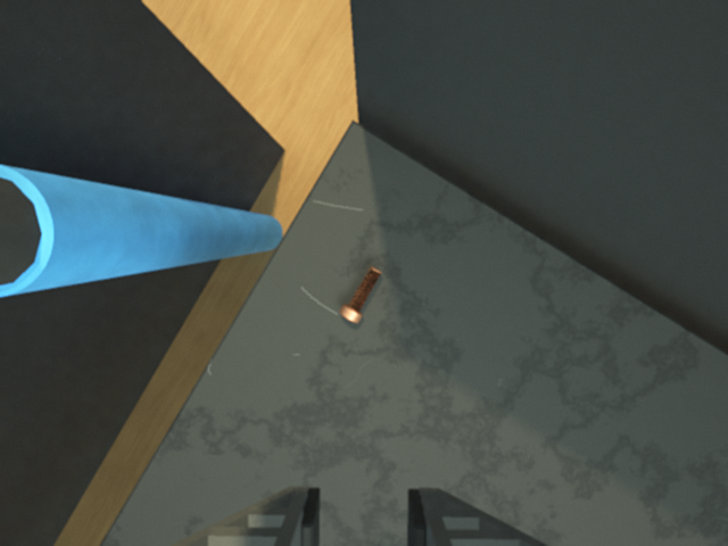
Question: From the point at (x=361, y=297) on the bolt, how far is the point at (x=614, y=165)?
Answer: Approx. 17.5cm.

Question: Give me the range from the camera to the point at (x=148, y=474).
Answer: Approx. 35.4cm.

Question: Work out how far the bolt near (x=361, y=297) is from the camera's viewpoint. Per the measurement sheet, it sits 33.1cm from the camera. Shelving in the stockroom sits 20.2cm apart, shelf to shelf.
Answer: 33.1cm.

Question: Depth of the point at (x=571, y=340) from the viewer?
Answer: Approx. 34.5cm.

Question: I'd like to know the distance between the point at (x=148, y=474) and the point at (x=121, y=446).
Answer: Approx. 107cm.

